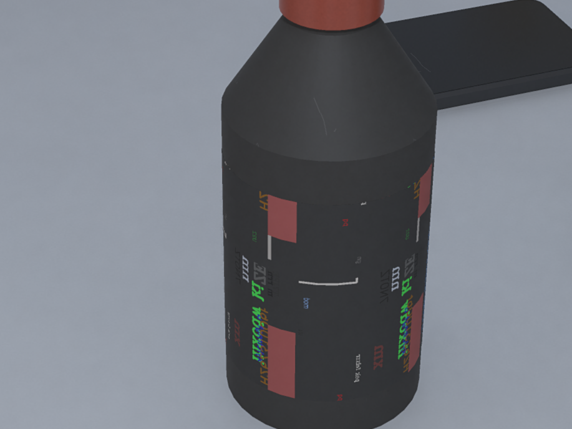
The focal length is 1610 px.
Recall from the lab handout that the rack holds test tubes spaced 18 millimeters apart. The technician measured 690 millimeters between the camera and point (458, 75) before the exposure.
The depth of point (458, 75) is 690 millimeters.
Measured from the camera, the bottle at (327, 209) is 464 millimeters away.
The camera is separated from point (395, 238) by 478 millimeters.
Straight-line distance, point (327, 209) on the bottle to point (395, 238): 27 millimeters.
